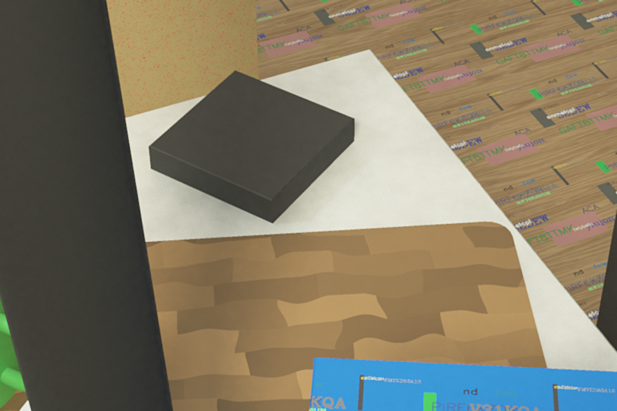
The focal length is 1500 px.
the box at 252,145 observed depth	100.9 centimeters
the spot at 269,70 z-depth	258.4 centimeters
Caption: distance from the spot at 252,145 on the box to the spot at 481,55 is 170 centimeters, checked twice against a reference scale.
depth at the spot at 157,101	144.8 centimeters
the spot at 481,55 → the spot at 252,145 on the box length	170 centimeters
